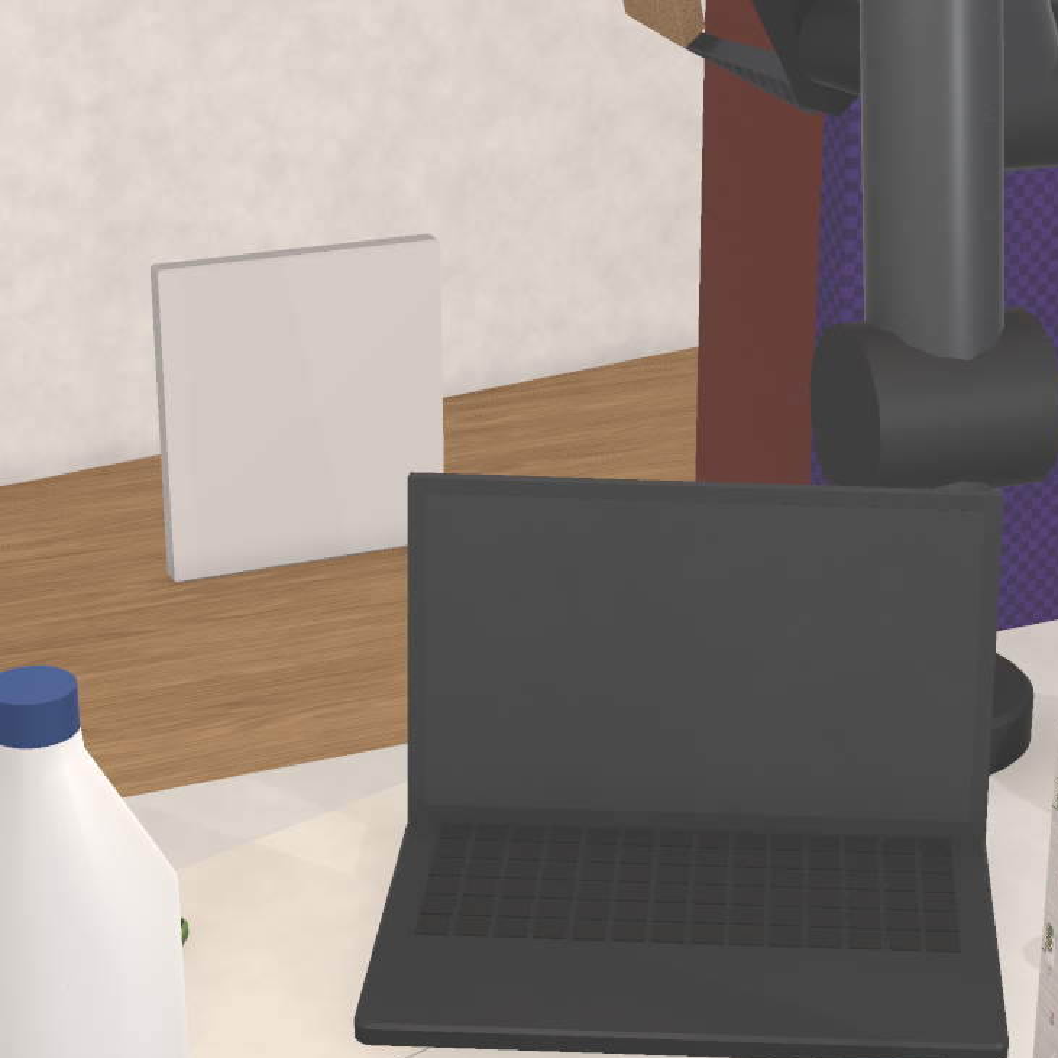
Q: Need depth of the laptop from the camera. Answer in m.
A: 1.48 meters.
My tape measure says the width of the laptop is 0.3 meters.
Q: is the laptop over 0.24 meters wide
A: Yep.
